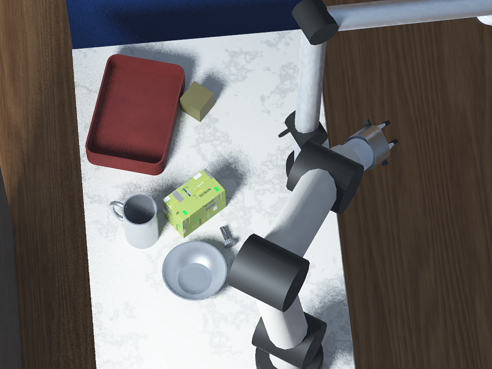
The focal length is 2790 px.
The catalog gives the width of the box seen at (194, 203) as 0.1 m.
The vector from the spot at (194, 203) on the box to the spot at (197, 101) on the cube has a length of 0.19 m.
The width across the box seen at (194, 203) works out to 0.1 m.
